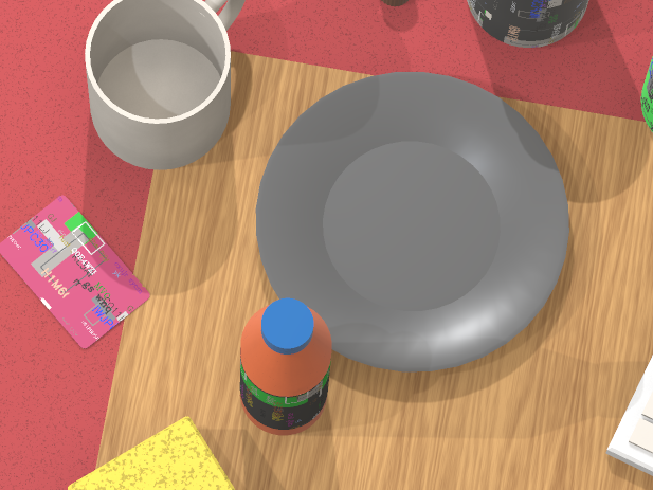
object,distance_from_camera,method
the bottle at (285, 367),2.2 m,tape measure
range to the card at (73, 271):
2.3 m
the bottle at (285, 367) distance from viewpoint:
2.2 m
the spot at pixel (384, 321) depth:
2.3 m
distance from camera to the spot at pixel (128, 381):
2.3 m
